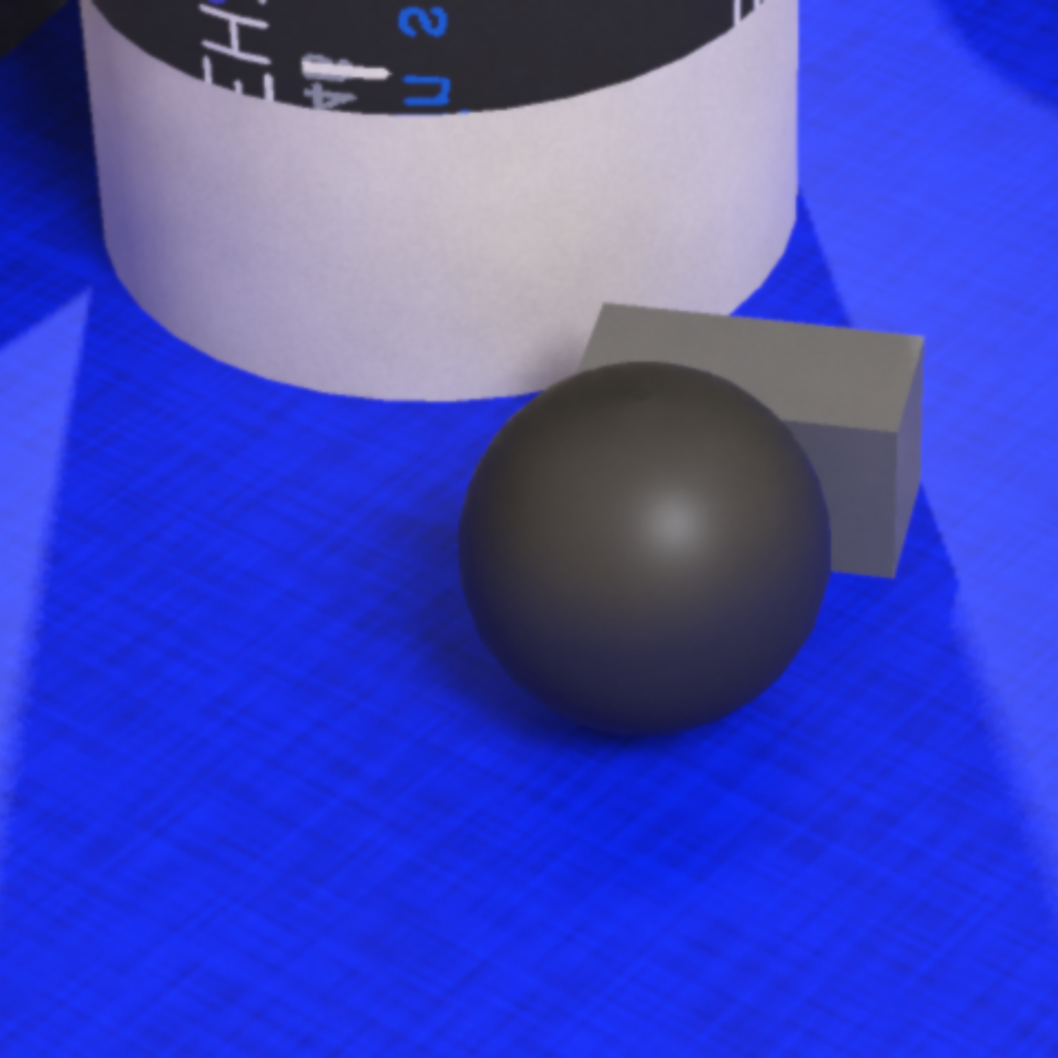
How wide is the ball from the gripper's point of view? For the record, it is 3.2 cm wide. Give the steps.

Actual span ≈ 3.2 cm (given)
There's nothing to calculate: the width is 3.2 cm.
